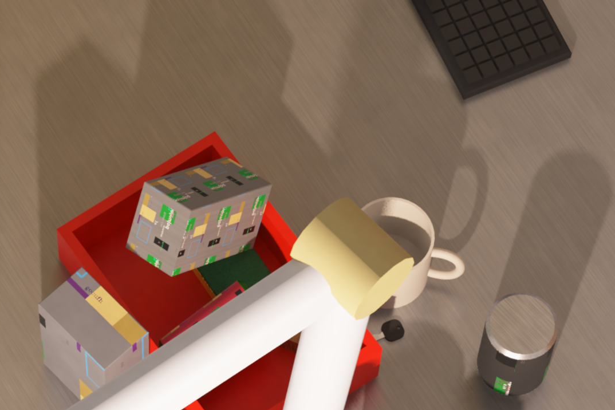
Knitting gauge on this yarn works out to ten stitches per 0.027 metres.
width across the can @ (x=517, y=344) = 0.07 metres
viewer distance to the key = 3.34 metres
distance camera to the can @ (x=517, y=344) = 3.23 metres
